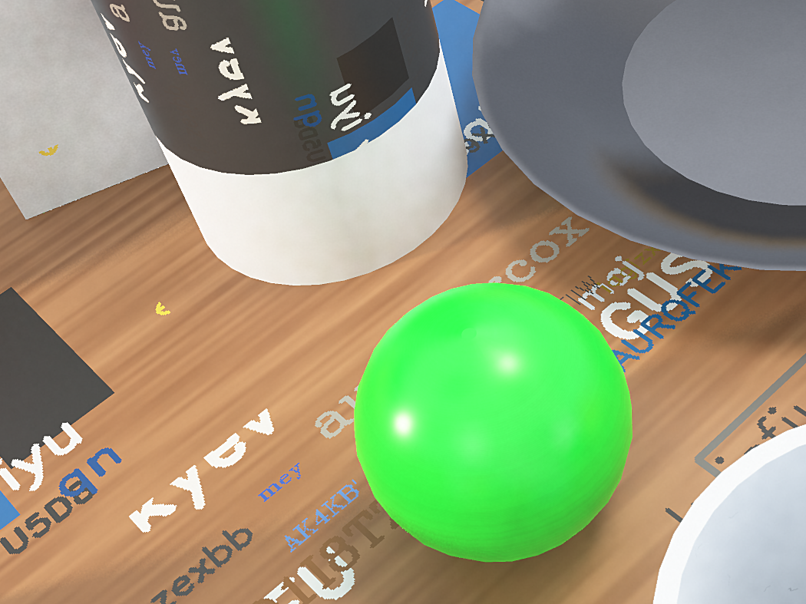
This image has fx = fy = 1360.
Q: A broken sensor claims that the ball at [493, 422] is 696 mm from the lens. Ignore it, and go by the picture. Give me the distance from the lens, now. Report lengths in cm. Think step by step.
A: Physical size ≈ 5.4 cm
Edges: (355, 426), (632, 418)
Size in the image = √((632 − 355)² + (426 − 418)²) = 277 px
Depth = focal length × physical size ÷ size in the image = 1360 × 5.4 ÷ 277 = 26.5 cm
